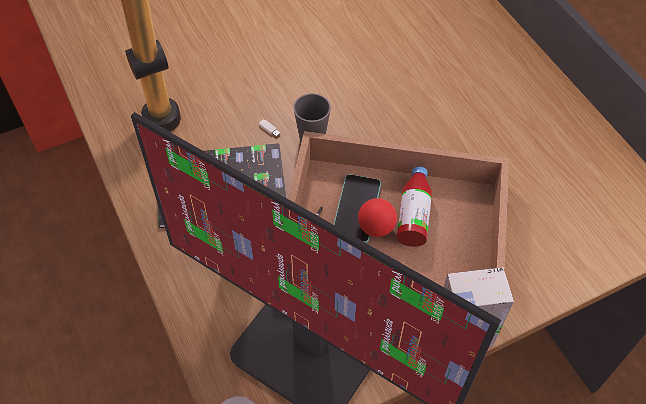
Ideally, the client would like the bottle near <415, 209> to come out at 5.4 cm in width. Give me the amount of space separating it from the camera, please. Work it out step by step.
Real size ≈ 5.5 cm
Endpoints: (400, 204), (430, 208)
Size in pixels = √((430 - 400)² + (208 - 204)²) = 30 px
Focal length ≈ 770 px
Distance from the camera = focal length · real size / size in pixels = 770 · 5.5 / 30 = 141.2 cm
